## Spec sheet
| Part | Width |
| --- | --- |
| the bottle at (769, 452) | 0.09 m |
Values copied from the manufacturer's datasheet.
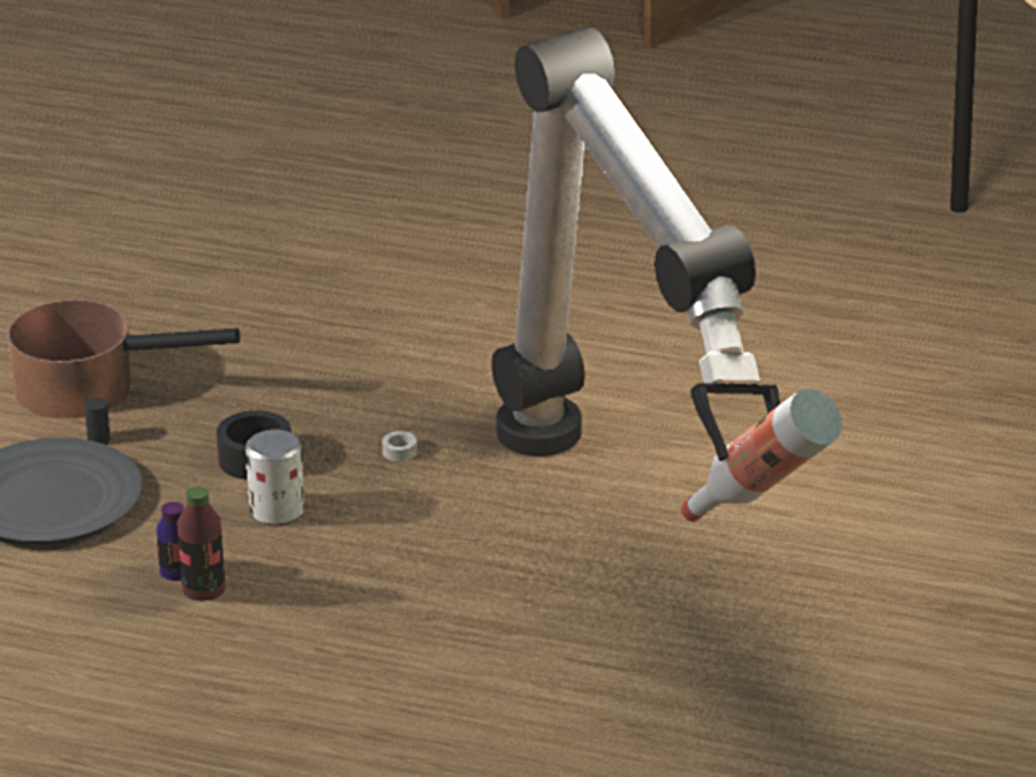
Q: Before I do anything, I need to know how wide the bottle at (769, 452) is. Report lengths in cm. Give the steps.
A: Physical size: about 9.0 cm (your figure)
There's nothing to calculate: the width is 9.0 cm.
